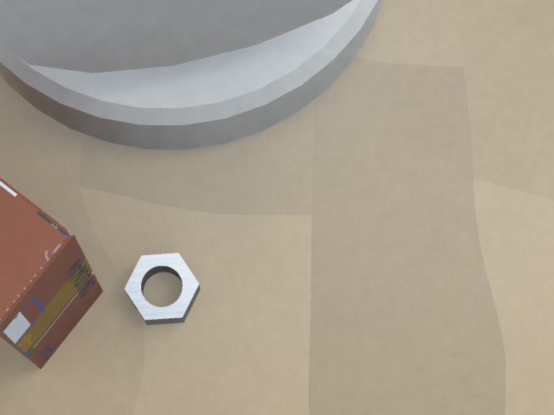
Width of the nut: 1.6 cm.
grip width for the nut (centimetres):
1.6
